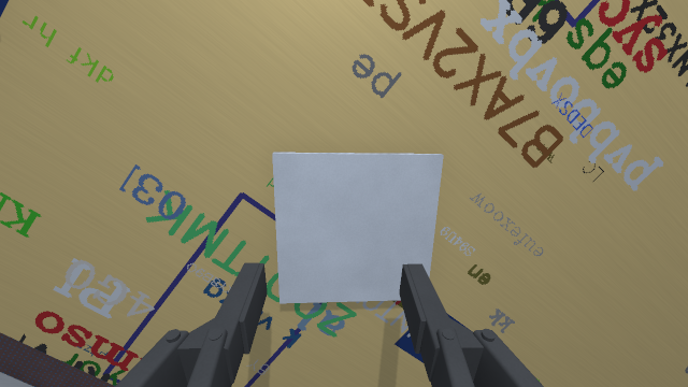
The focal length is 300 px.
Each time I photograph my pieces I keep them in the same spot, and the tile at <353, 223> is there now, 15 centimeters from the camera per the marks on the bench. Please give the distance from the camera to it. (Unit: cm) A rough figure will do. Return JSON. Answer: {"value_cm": 15}
